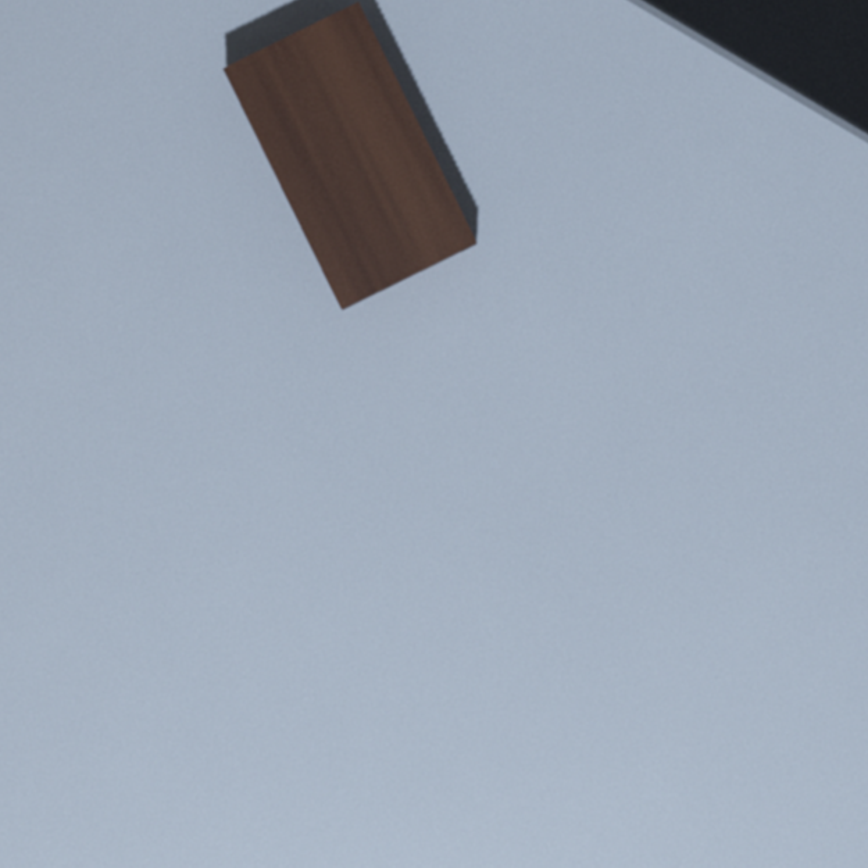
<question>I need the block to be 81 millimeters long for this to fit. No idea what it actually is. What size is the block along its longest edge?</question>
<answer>60 millimeters.</answer>
